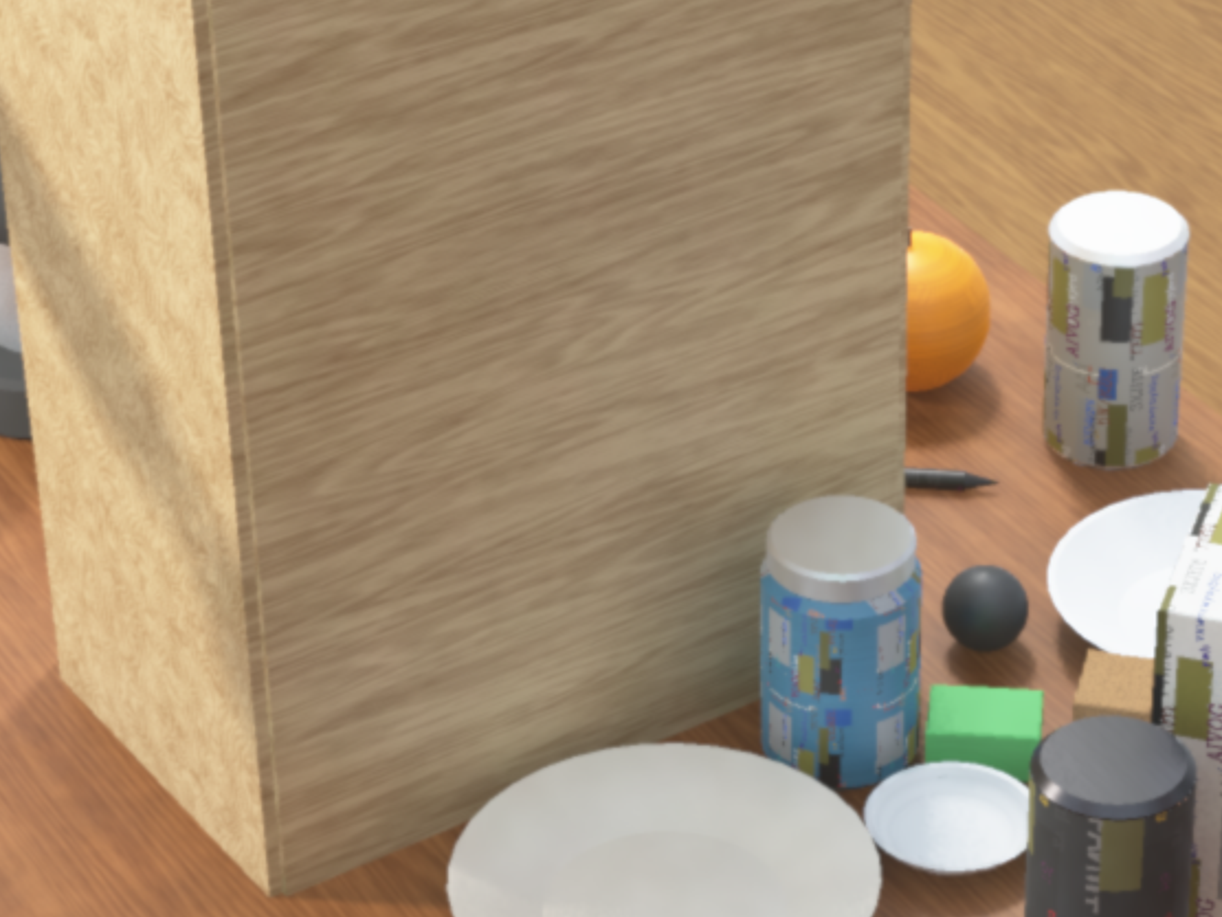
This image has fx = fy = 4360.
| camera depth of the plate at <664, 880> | 1.85 m |
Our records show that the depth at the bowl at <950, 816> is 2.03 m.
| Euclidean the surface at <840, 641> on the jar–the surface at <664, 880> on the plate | 0.14 m |
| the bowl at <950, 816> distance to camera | 2.03 m |
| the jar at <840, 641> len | 0.14 m |
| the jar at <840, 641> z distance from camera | 2 m |
